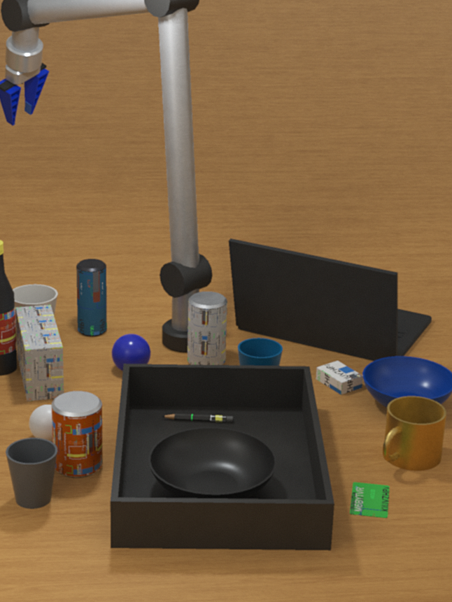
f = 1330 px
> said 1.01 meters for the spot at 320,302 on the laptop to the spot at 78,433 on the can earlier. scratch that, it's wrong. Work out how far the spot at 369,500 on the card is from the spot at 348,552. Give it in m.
Roughly 0.13 meters.
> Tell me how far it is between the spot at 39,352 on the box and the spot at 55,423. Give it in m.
Roughly 0.23 meters.
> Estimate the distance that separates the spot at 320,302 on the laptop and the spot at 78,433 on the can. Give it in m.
Roughly 0.57 meters.
